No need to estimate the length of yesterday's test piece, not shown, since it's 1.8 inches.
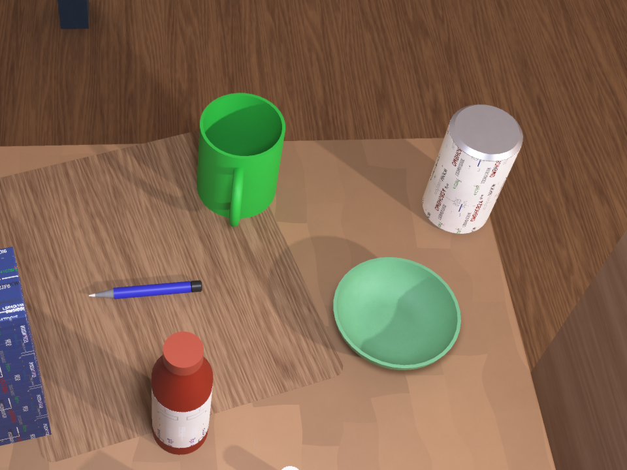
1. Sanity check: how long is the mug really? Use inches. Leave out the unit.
5.1
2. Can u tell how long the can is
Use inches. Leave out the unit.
5.2
